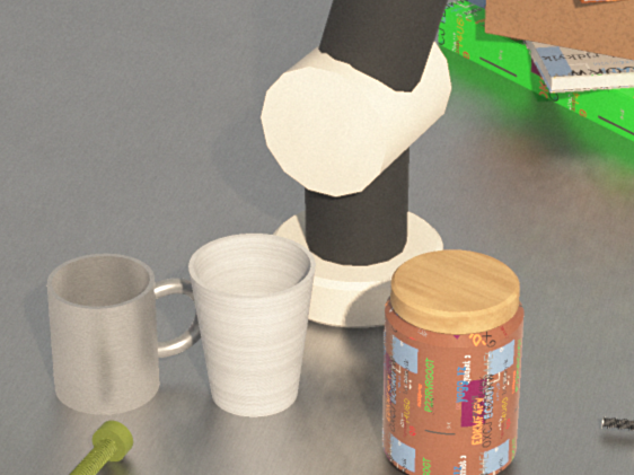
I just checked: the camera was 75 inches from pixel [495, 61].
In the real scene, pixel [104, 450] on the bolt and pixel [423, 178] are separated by 18 inches, point to point.
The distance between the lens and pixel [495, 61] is 75 inches.
